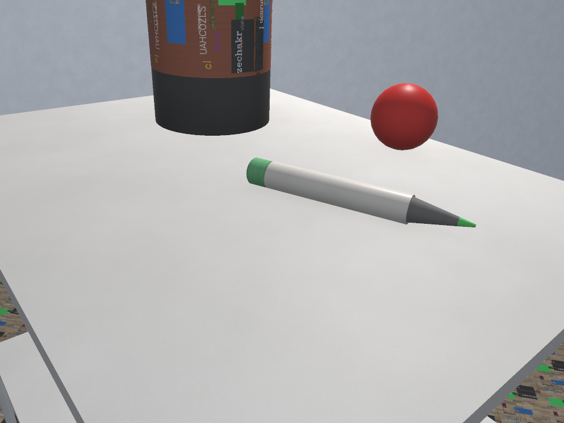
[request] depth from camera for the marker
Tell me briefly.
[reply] 9.3 in from the camera.
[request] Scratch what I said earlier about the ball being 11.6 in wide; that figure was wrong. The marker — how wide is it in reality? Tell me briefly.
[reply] 0.6 in or so.
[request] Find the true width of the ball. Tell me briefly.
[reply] About 1.6 in across.
